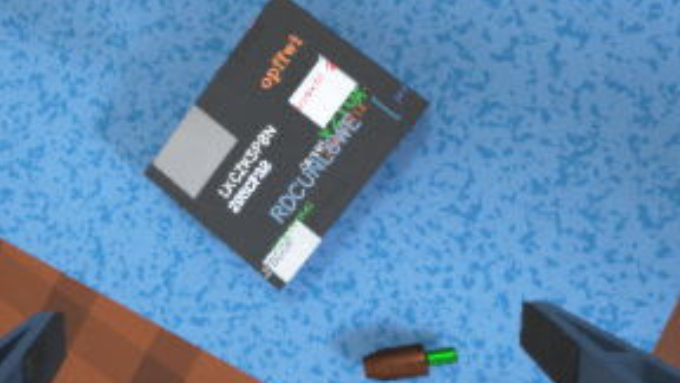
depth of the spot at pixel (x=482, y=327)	22.6 centimeters
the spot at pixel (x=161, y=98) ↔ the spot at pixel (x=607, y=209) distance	17.1 centimeters
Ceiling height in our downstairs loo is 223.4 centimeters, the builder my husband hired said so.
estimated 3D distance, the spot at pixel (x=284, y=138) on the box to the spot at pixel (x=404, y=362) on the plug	9.1 centimeters
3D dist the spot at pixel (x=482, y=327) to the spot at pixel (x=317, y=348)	6.2 centimeters
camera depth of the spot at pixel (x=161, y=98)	22.8 centimeters
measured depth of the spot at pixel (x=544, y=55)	21.3 centimeters
